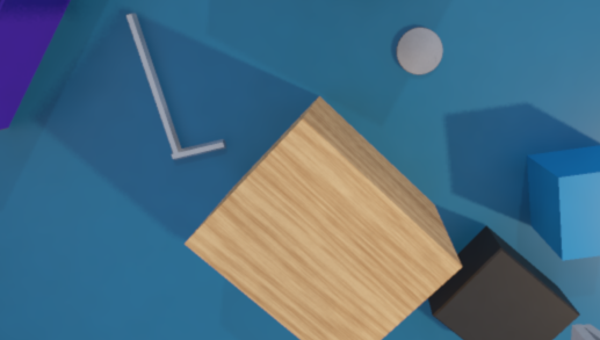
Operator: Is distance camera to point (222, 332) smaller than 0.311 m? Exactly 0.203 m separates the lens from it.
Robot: Yes
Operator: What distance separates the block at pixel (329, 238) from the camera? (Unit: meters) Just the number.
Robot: 0.13
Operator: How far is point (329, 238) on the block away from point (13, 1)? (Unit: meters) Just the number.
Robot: 0.118
